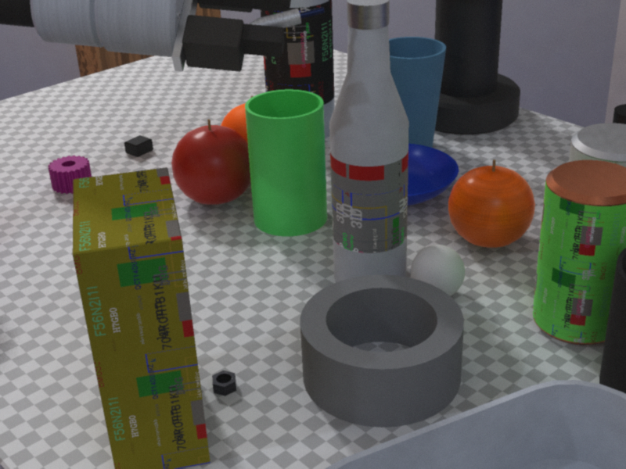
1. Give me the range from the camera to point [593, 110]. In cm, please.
304.2
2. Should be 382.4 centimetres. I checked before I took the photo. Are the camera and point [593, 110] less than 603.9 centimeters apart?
yes
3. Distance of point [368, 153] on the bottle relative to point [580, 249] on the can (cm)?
20.7
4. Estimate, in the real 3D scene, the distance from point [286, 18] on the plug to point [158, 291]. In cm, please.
27.7
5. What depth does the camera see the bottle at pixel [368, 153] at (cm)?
83.9
